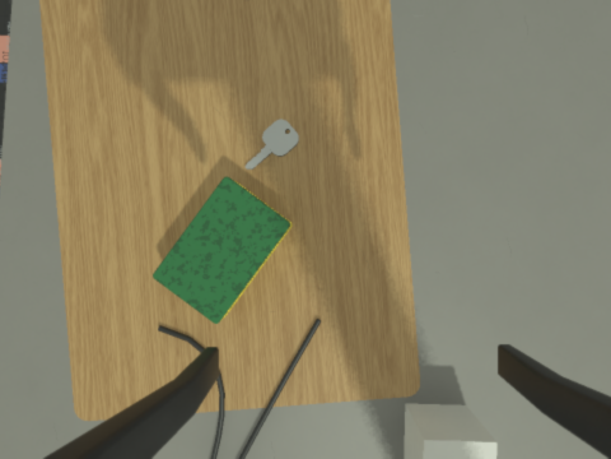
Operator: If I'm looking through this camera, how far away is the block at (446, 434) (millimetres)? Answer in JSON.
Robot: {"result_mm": 227}
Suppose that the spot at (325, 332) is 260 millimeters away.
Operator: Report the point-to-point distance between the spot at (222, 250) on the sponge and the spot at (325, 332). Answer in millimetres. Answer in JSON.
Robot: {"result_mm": 97}
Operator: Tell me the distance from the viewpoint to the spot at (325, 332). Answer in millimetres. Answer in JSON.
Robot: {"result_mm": 260}
